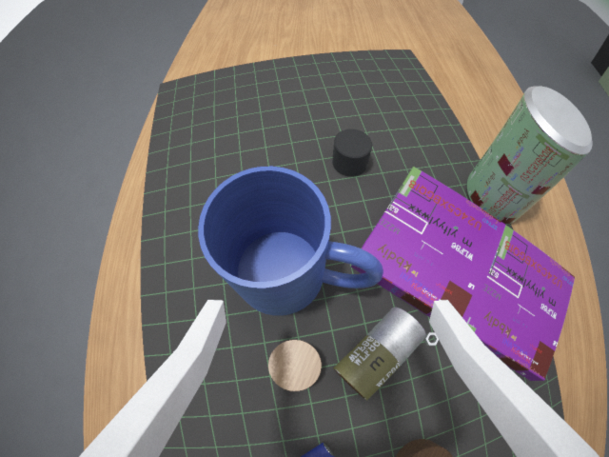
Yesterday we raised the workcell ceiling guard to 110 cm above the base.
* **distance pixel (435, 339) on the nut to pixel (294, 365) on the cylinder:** 11.1 cm
